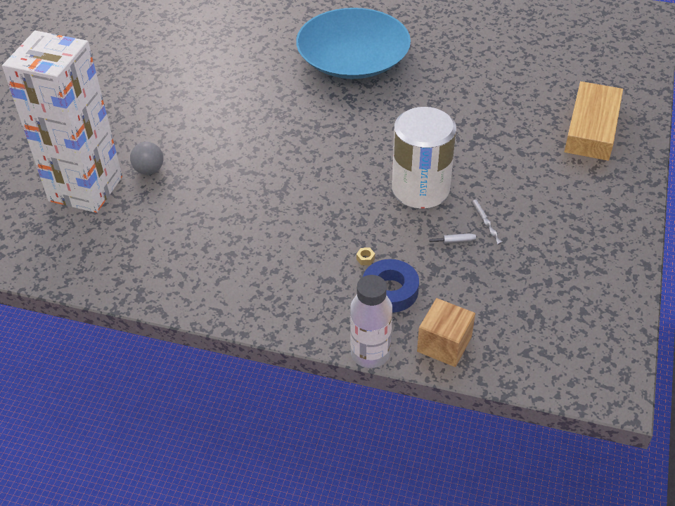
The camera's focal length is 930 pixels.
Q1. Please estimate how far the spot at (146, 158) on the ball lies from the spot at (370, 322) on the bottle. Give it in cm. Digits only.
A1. 41.4

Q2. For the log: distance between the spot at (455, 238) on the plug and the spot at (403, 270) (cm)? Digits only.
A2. 9

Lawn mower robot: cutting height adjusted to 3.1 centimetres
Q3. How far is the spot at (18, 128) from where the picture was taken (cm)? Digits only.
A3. 128.6

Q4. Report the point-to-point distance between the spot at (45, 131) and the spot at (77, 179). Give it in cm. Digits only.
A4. 7.4

